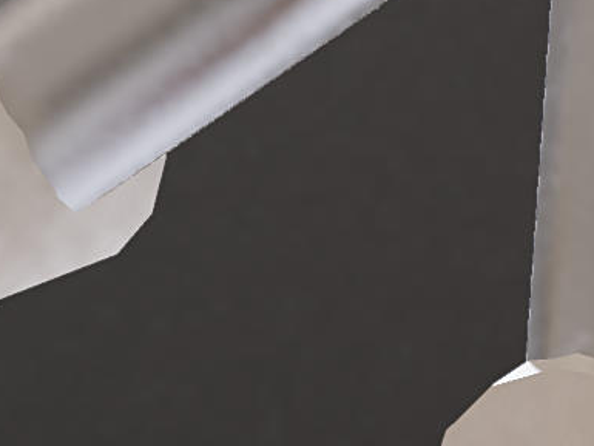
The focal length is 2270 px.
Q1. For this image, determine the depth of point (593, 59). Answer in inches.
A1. 26.9 in.

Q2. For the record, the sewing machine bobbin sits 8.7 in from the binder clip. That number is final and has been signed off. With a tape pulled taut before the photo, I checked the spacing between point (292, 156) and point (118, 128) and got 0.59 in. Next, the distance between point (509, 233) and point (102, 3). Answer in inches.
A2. 111.7 in.

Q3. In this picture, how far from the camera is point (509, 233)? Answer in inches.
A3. 139.3 in.

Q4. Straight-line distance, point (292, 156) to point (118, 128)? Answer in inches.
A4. 0.59 in can't be right. It looks like about 103.6 in.

